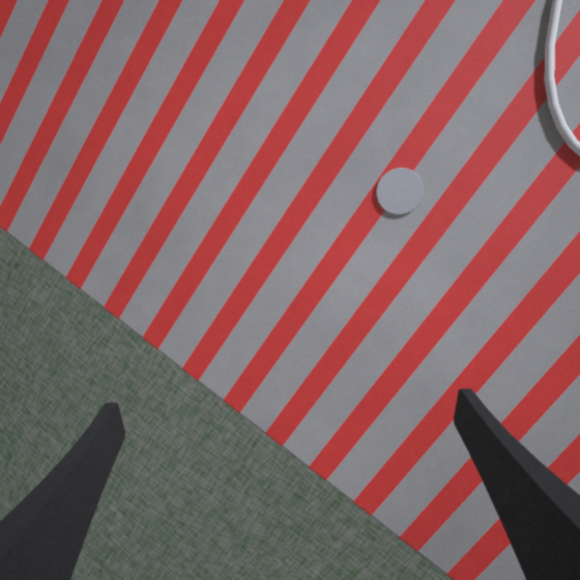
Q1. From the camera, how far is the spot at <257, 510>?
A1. Seen from the camera, the spot at <257, 510> lies at a depth of 112 cm.

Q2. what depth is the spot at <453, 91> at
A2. Seen from the camera, the spot at <453, 91> lies at a depth of 18 cm.

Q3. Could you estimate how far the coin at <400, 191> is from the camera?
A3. The z-distance from the camera to the coin at <400, 191> is 19 cm.

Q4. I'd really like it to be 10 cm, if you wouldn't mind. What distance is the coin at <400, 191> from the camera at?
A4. The coin at <400, 191> sits 19 cm from the camera.

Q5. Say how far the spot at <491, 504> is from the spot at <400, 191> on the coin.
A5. Going straight from the spot at <400, 191> on the coin to the spot at <491, 504> covers 16 cm.

